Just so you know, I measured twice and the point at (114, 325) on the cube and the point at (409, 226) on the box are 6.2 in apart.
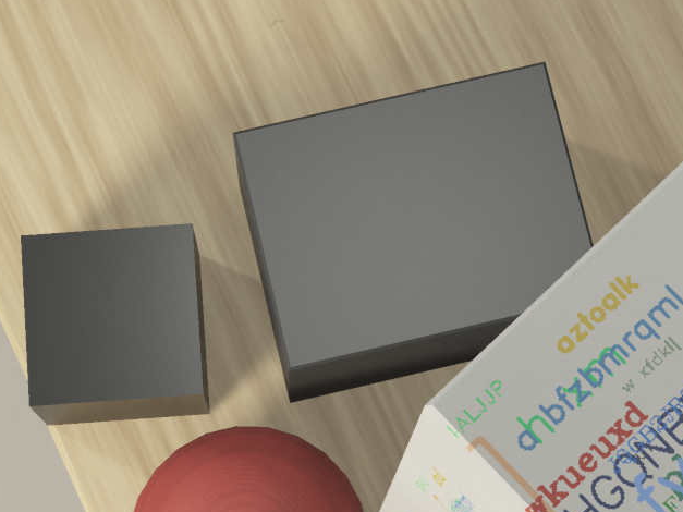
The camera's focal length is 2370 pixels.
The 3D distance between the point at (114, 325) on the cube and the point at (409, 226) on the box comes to 6.2 in.
